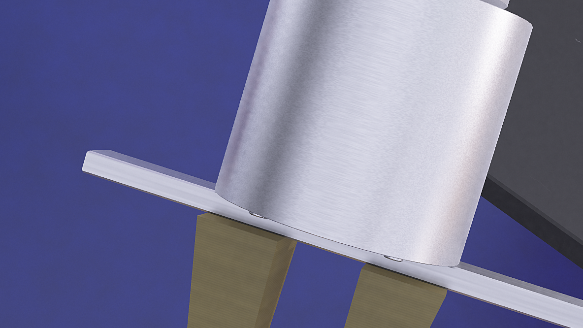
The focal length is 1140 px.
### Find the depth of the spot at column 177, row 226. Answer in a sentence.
The spot at column 177, row 226 is at a depth of 1786 millimeters.

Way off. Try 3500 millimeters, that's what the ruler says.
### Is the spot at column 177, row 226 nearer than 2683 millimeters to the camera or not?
No

